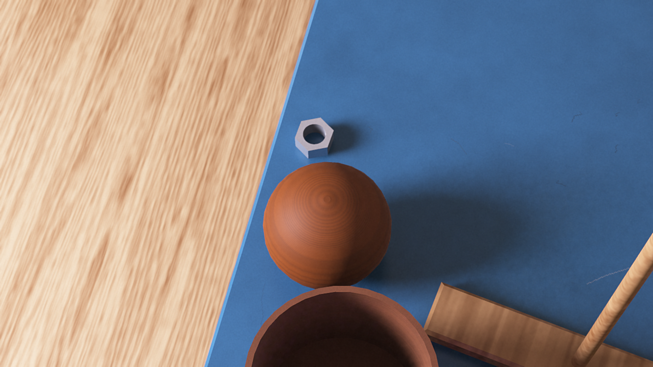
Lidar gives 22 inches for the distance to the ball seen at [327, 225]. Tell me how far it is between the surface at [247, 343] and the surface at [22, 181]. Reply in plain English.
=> Straight-line distance, the surface at [247, 343] to the surface at [22, 181]: 39.2 inches.
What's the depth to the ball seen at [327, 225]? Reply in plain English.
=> Along the camera's viewing axis, the ball seen at [327, 225] is 22 inches out.
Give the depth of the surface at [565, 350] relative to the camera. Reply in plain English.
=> Relative to the camera, the surface at [565, 350] sits at a depth of 23 inches.
